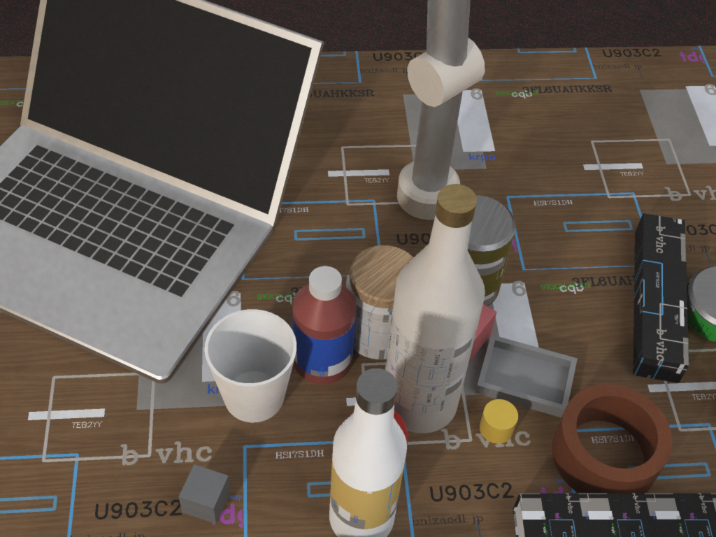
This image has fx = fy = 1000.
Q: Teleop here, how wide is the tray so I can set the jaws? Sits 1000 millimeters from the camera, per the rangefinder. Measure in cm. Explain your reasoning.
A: Depth ≈ 100.0 cm (from the question)
Endpoints: (483, 364), (571, 388)
Size in pixels = sqrt((571 - 483)^2 + (388 - 364)^2) = 91 px
True size = depth * size in pixels / focal length = 100.0 * 91 / 1000 = 9.1 cm
